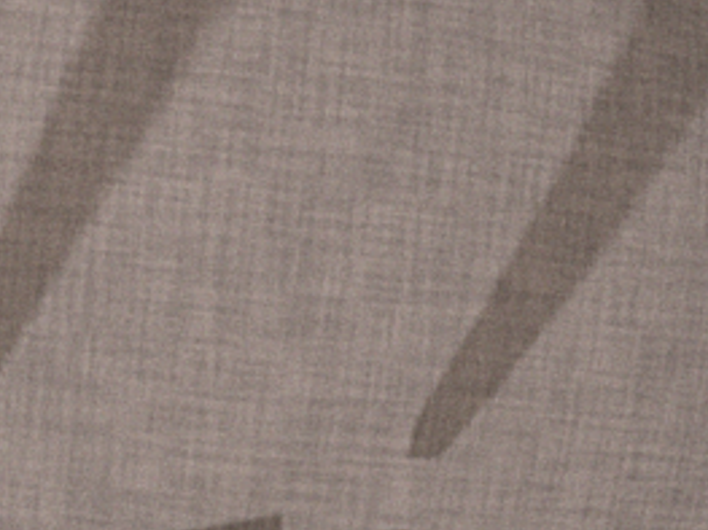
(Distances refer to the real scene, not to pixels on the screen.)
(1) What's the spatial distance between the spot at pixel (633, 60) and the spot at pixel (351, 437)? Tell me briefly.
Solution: Approximately 8.5 centimetres.
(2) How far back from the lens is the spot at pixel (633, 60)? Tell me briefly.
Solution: It's about 14.8 centimetres away.
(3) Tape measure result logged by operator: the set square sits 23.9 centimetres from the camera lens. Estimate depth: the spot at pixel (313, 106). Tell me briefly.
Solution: The spot at pixel (313, 106) sits about 13.8 centimetres away.
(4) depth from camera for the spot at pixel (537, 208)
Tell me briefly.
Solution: That's 14.5 centimetres.
